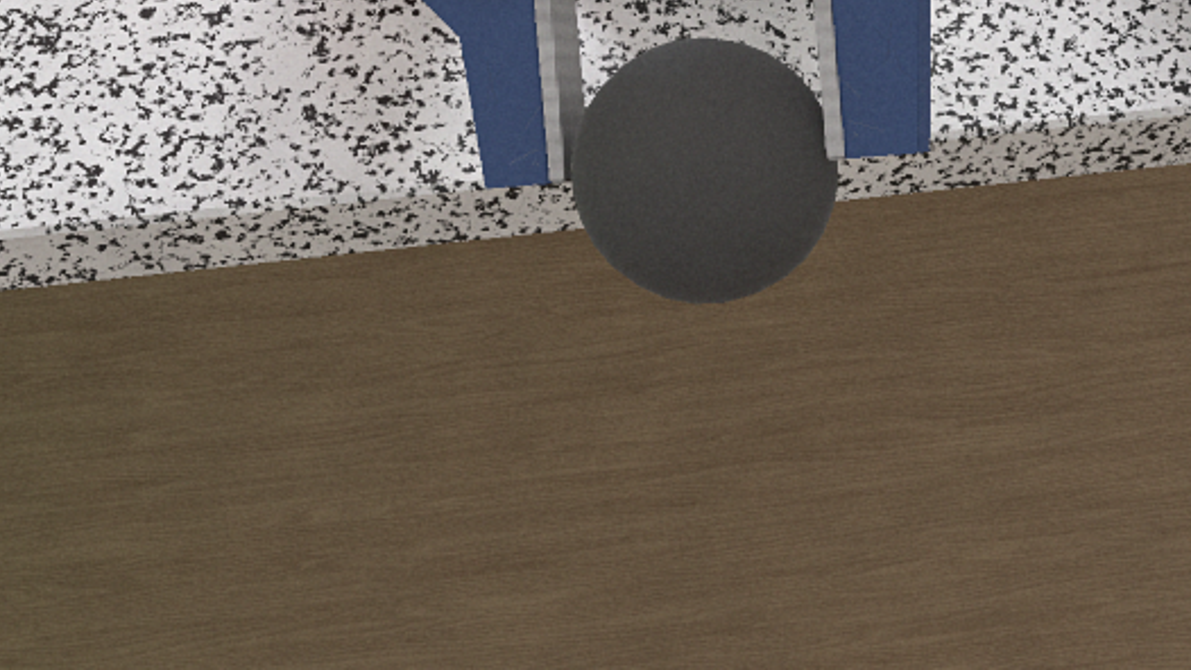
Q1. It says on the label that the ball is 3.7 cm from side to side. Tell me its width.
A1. Measured across, the ball comes to 3.7 cm.

